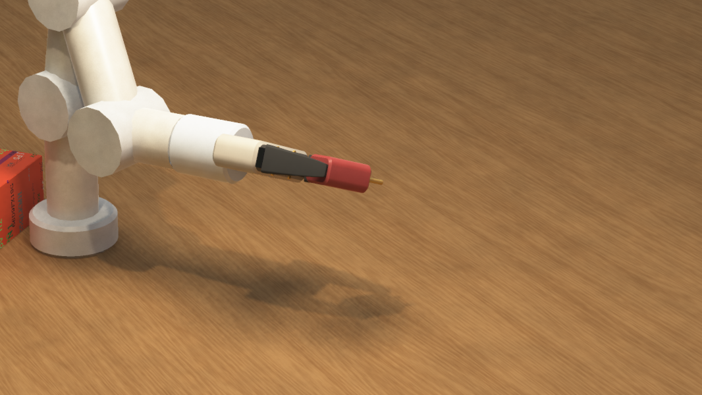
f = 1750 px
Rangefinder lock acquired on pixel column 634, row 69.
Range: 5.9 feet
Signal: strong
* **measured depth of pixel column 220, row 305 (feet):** 4.2
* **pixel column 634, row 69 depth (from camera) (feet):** 5.9
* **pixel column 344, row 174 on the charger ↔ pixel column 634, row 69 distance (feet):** 2.3
